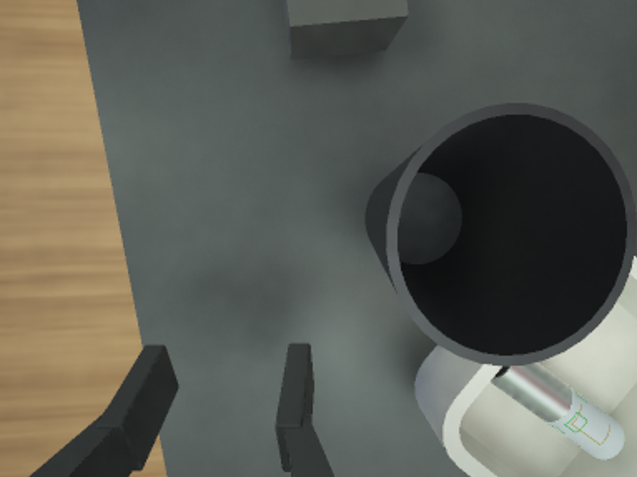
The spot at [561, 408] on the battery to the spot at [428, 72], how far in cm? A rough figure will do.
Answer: around 17 cm
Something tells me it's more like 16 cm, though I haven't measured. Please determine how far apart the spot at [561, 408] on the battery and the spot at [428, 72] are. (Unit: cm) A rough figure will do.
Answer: around 17 cm
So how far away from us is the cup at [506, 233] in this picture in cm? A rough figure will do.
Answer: around 15 cm
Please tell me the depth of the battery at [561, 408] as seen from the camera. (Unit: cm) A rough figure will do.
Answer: around 17 cm
